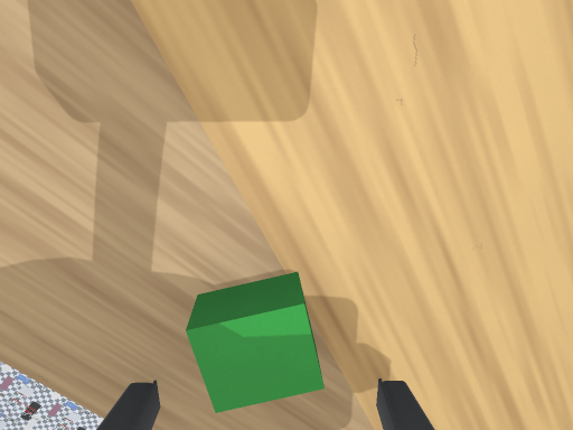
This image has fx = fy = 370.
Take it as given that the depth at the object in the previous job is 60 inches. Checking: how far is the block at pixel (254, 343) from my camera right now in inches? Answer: 4
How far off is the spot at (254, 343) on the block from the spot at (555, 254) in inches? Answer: 3
